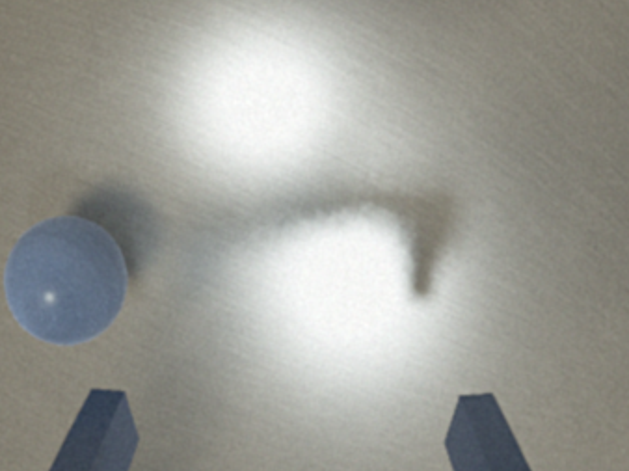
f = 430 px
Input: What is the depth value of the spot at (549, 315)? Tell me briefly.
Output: Looks like 16.2 cm.
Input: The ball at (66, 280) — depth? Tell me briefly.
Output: Approximately 10.7 cm.
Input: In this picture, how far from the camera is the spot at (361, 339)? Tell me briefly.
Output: The camera is 16.2 cm from the spot at (361, 339).
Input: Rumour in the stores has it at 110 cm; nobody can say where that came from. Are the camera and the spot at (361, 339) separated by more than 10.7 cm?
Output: Yes.
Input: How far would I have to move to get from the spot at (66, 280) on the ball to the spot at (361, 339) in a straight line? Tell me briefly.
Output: About 10.8 cm, straight-line.
